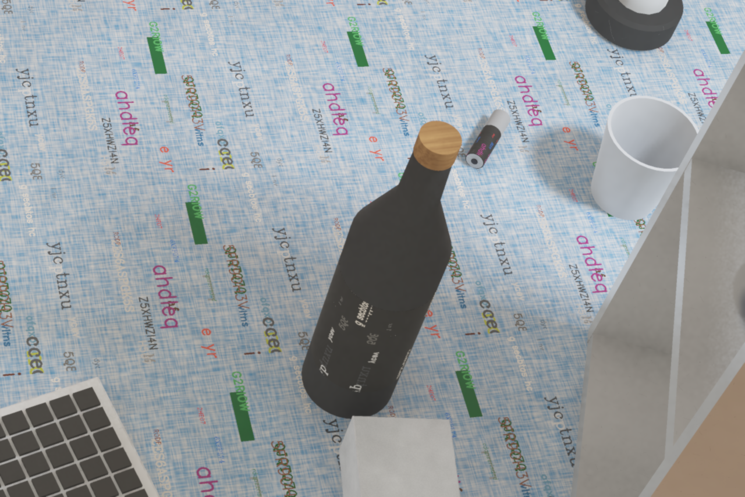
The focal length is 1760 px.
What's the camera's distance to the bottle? Roughly 1.25 m.
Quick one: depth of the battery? Roughly 1.58 m.
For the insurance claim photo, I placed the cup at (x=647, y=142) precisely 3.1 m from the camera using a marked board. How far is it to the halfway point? 1.55 m.
